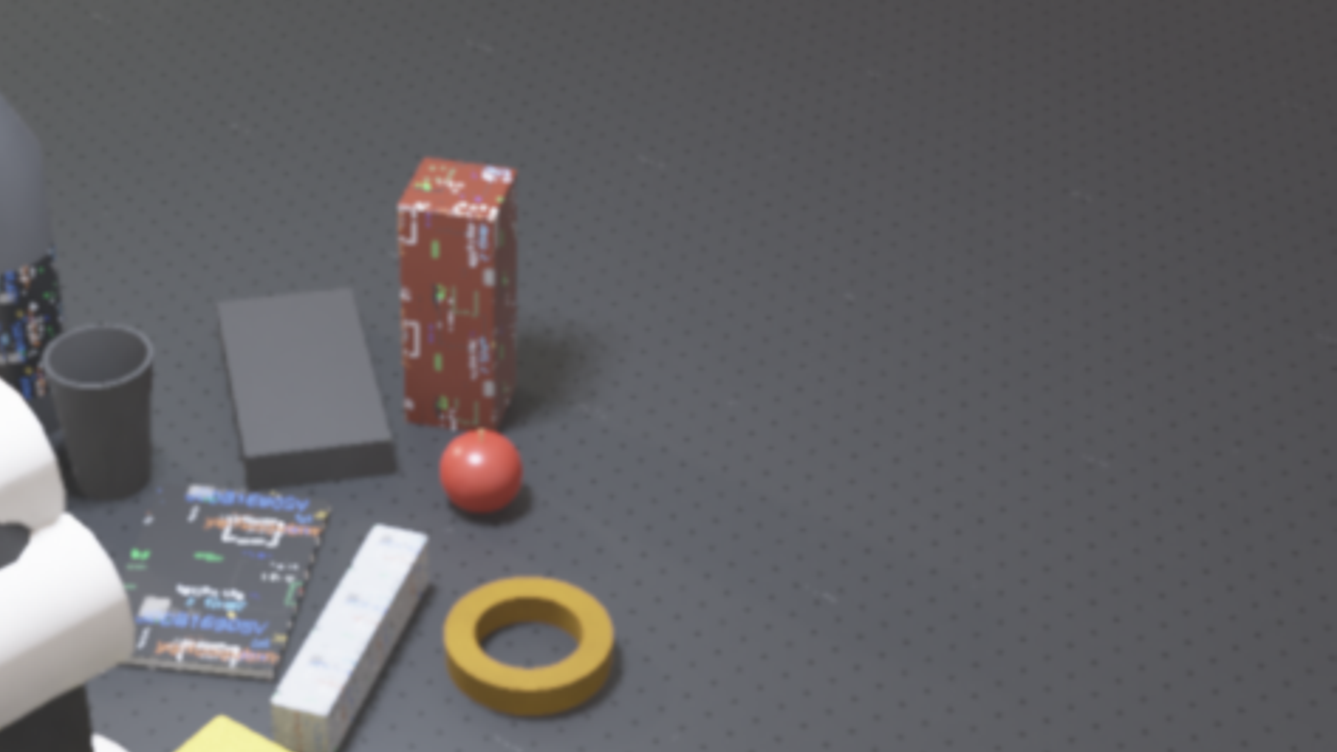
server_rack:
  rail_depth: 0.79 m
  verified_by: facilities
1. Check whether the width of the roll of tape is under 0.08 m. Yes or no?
no
